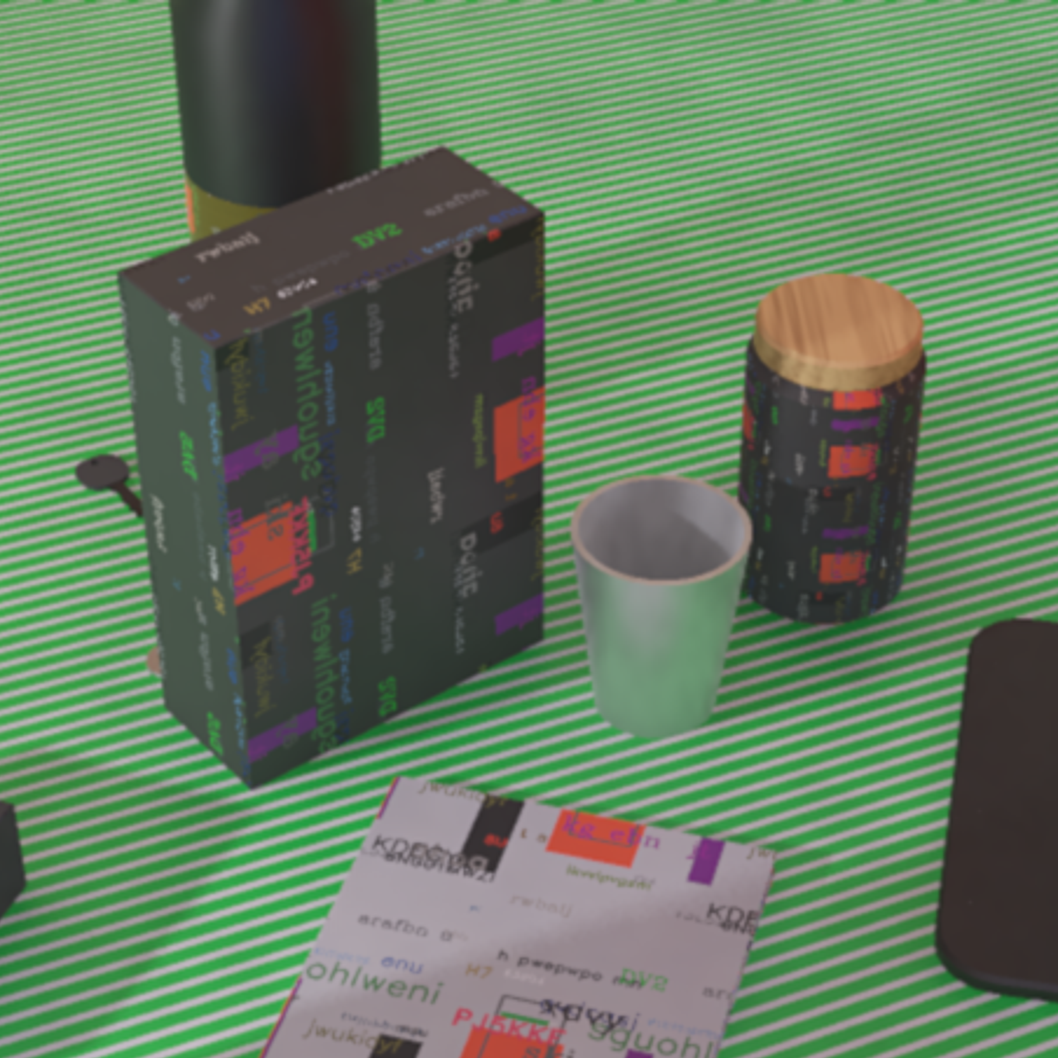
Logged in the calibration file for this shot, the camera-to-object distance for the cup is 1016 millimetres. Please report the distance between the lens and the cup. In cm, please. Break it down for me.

Depth = 101.6 cm (from the question)
There's nothing to calculate: the depth is 101.6 cm.
